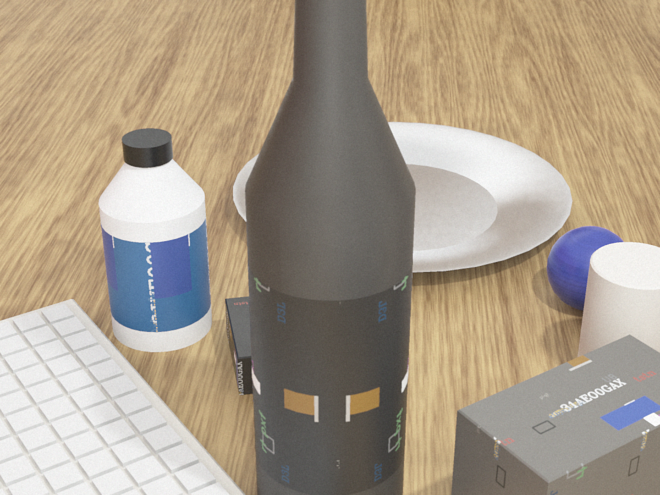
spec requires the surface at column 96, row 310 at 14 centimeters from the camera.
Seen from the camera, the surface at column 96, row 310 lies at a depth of 76 centimeters.
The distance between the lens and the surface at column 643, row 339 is 63 centimeters.
